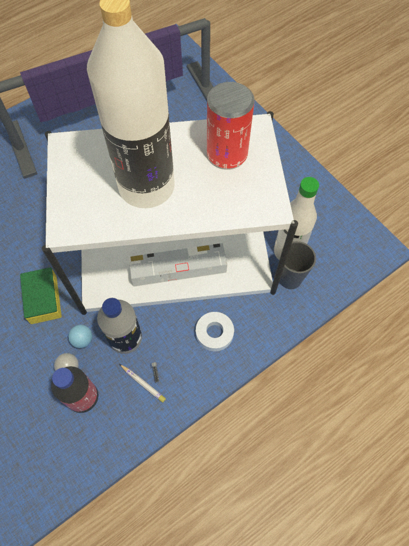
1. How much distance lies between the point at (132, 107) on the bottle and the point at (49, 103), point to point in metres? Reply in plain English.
Approximately 0.549 m.
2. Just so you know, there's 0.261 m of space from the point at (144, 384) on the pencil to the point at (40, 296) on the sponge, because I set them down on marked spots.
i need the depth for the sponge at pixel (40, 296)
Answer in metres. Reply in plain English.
0.972 m.
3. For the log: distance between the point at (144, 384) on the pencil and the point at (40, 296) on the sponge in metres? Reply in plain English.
0.261 m, going by the figure you gave.
